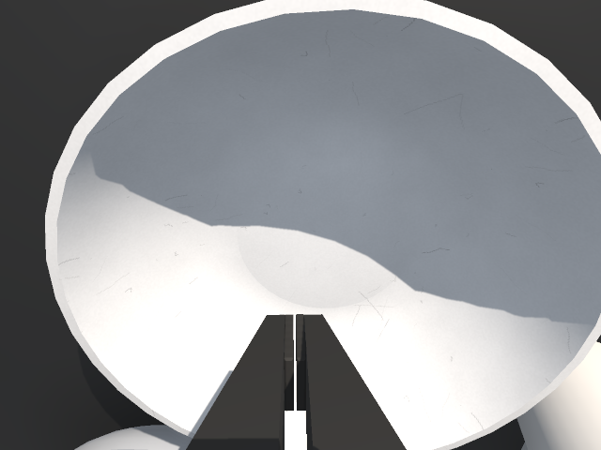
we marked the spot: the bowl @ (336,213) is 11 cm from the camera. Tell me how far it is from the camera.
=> 11 cm.
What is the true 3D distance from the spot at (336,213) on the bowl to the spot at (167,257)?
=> 5 cm.
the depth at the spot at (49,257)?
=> 8 cm.
